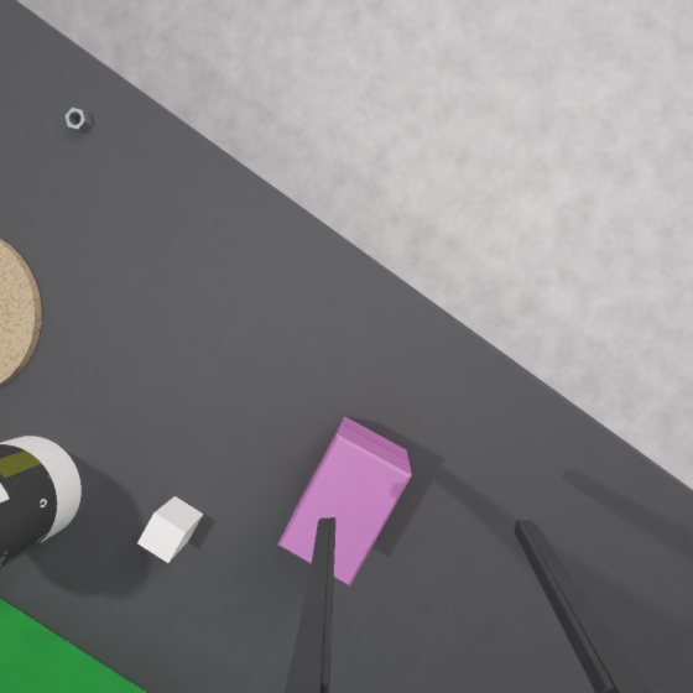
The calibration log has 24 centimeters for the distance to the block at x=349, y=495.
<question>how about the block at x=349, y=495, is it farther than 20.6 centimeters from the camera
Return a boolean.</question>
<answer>true</answer>
